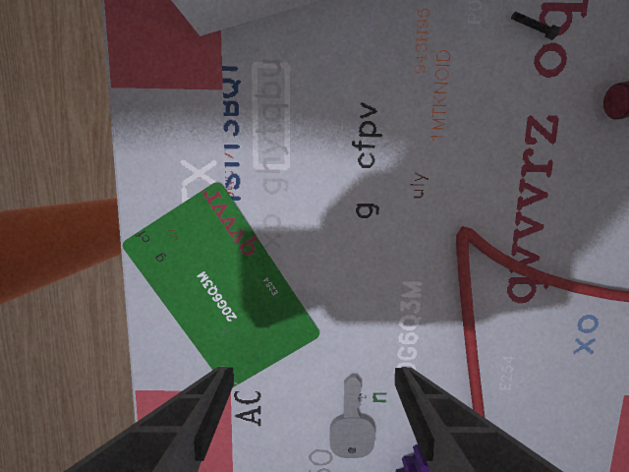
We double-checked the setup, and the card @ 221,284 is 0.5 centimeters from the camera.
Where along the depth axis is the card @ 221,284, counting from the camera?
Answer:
About 16 centimeters, going by the photo. Is 0.5 centimeters a typo?
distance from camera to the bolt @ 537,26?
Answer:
14 centimeters
